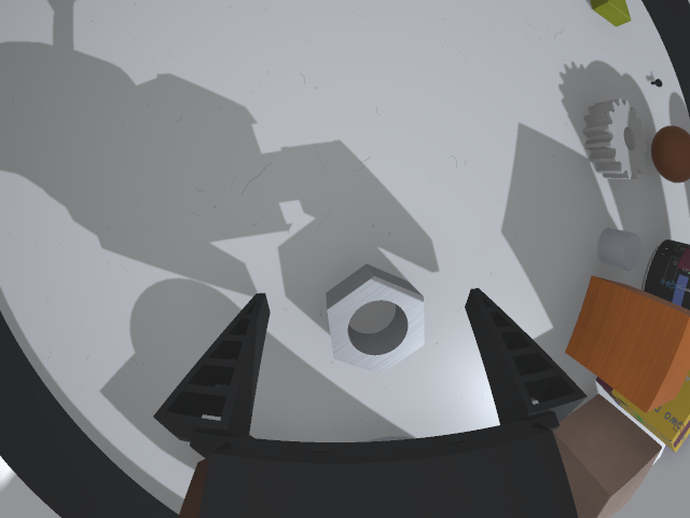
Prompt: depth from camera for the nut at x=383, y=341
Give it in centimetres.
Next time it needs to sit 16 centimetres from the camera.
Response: 13 cm.

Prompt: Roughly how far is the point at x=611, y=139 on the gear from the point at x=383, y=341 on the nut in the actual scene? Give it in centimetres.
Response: 16.4 cm.

